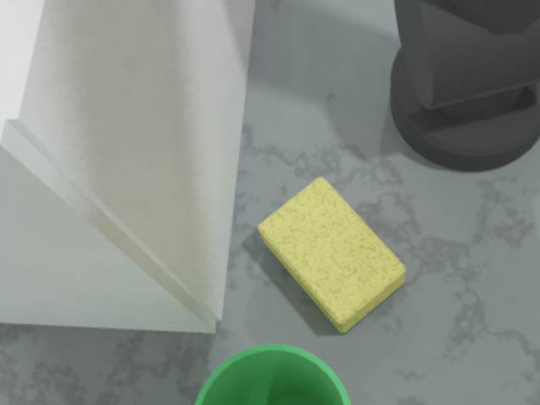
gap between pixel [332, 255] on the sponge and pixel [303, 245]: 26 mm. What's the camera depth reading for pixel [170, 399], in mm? 620
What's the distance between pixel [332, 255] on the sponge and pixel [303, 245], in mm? 26
